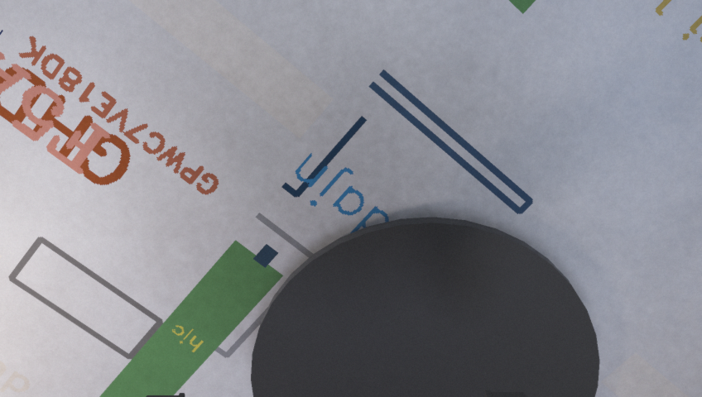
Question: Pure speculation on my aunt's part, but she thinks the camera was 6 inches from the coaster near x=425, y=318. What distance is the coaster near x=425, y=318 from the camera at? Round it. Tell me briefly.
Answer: It's about 7 inches away.

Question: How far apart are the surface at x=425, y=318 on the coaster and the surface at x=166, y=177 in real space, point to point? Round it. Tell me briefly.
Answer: Looks like 3 inches.

